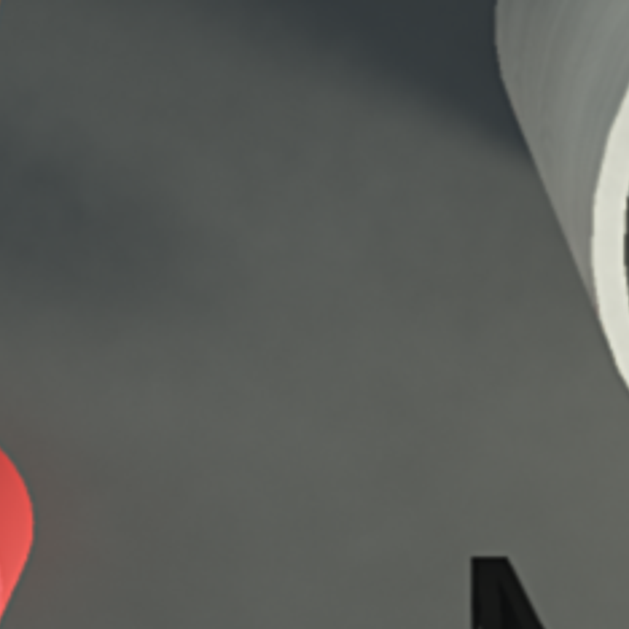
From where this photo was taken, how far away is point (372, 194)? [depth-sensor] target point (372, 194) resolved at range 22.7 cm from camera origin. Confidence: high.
Based on your figure, 22.7 cm.
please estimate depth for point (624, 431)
Depth: 25.1 cm.
